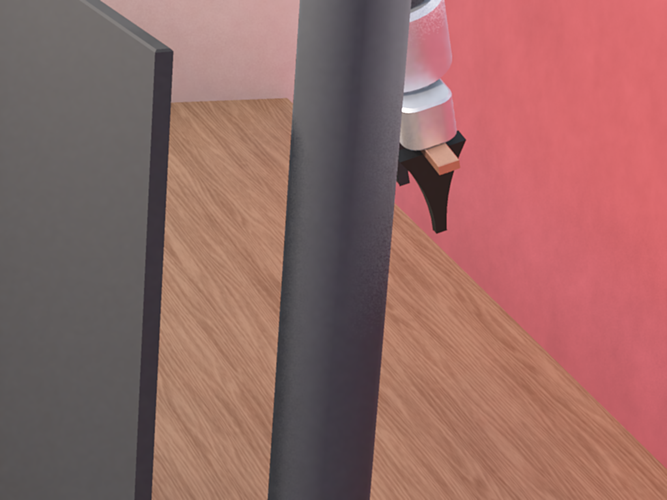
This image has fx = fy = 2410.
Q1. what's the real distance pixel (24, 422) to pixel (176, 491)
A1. 446 mm or so.

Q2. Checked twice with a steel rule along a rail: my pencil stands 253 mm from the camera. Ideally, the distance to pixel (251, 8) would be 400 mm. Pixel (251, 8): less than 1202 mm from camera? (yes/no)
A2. no

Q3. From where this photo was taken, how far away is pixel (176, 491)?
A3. I'd say 1557 mm.

